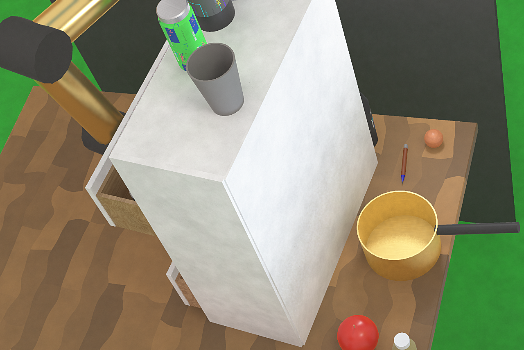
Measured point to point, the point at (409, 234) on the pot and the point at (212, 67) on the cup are 0.73 m apart.
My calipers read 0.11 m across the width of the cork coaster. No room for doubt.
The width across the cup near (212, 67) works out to 0.07 m.
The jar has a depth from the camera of 1.79 m.
